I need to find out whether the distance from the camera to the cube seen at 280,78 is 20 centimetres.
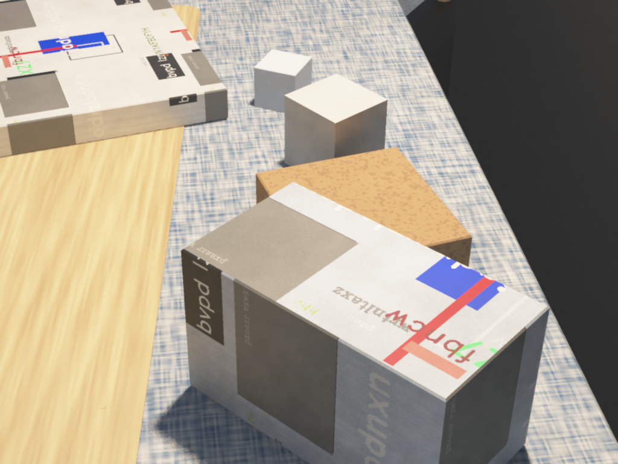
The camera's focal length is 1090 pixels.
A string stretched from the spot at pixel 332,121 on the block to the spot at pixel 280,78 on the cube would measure 9 centimetres.
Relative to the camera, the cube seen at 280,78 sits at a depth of 66 centimetres.
